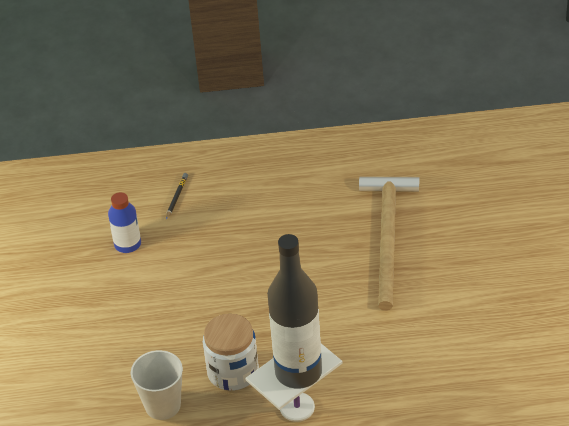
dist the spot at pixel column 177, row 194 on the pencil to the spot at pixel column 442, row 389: 0.7 m
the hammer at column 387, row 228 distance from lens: 2.9 m
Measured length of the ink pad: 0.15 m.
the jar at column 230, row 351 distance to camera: 2.6 m
